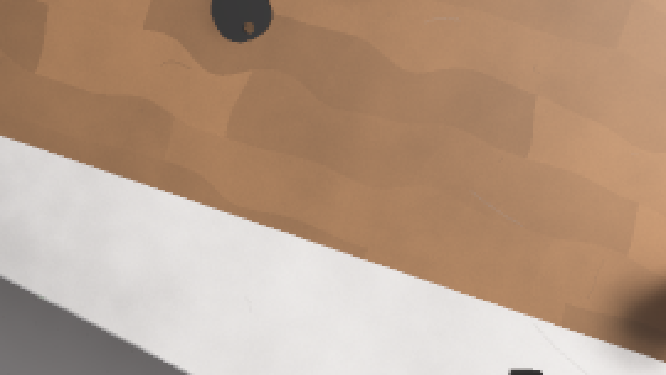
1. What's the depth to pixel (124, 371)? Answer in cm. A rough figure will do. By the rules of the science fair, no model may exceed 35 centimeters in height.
99 centimeters.
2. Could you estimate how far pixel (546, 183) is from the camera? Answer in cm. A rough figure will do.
33 centimeters.
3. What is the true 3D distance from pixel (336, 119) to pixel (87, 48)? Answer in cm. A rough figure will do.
9 centimeters.
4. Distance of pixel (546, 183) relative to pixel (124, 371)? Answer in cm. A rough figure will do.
75 centimeters.
